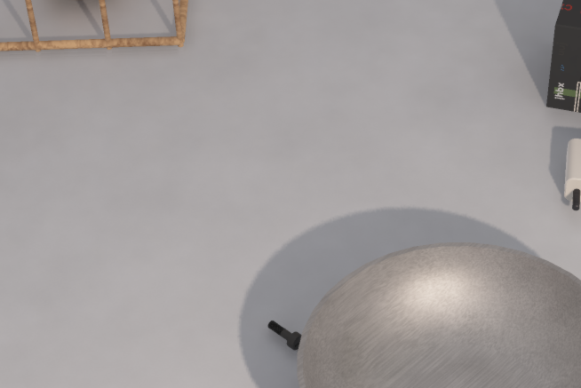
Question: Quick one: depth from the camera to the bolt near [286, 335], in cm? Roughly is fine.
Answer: 79 centimeters

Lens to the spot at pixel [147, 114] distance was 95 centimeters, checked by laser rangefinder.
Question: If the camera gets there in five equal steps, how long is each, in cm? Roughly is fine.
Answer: 19 centimeters

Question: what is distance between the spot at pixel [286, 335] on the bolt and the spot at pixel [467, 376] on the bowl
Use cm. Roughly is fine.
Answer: 10 centimeters

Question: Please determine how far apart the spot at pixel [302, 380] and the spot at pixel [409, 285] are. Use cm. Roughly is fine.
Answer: 10 centimeters

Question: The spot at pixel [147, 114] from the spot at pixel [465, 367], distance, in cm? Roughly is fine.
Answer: 30 centimeters

